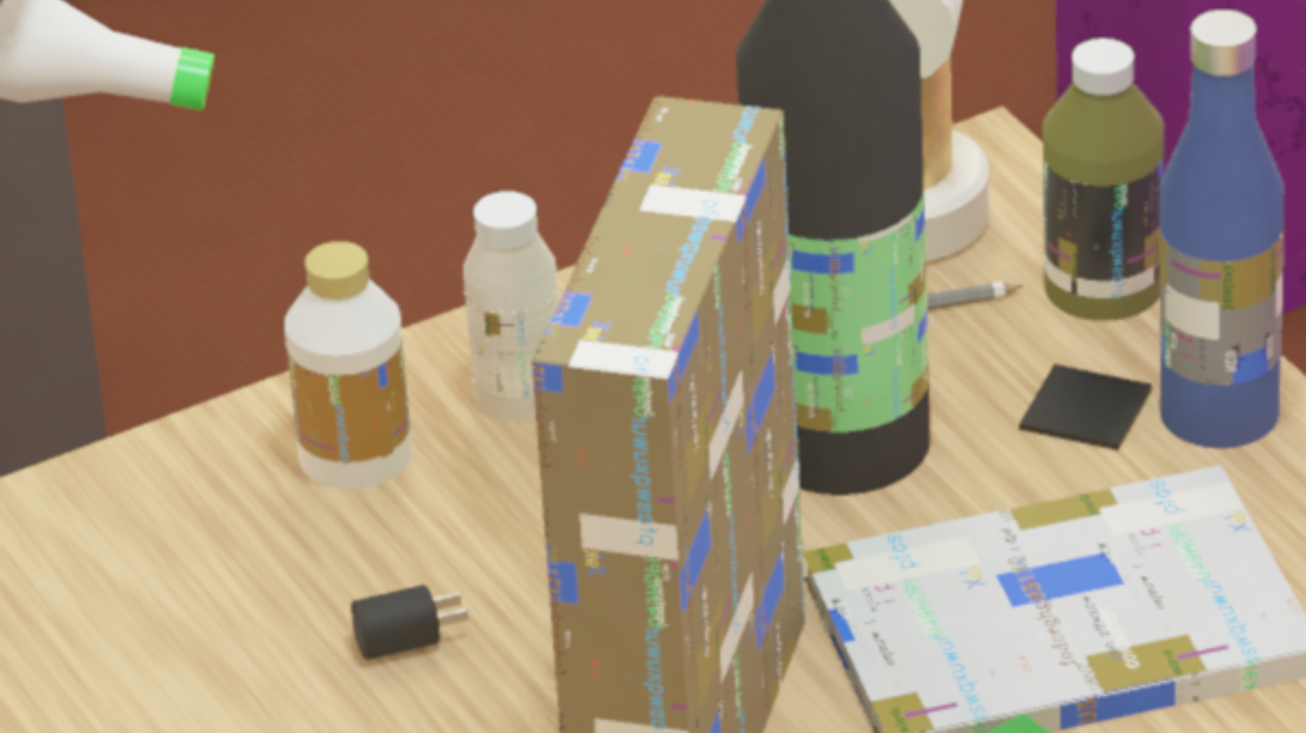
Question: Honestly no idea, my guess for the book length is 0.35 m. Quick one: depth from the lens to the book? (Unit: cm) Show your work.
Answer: Physical size ≈ 21.7 cm
Edges: (841, 660), (1275, 567)
Size in the image = √((1275 − 841)² + (660 − 567)²) = 444 px
Focal length ≈ 6000 px
Depth = focal length × physical size ÷ size in the image = 6000 × 21.7 ÷ 444 = 293.2 cm
